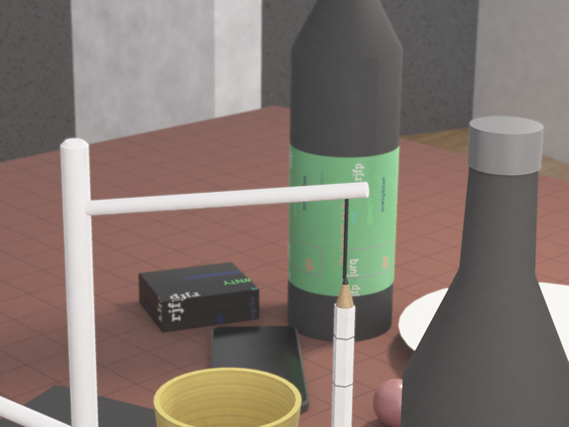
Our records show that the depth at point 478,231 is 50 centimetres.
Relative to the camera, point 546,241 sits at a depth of 120.5 centimetres.
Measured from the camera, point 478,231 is 50 centimetres away.
